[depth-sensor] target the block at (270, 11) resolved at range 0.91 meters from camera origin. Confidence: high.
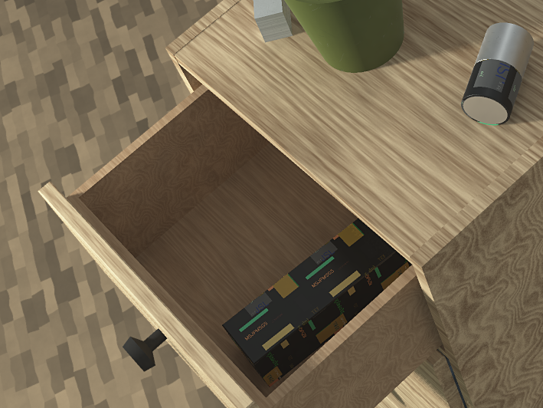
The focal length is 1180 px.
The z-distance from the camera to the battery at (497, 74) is 0.808 meters.
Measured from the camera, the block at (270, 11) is 0.91 meters away.
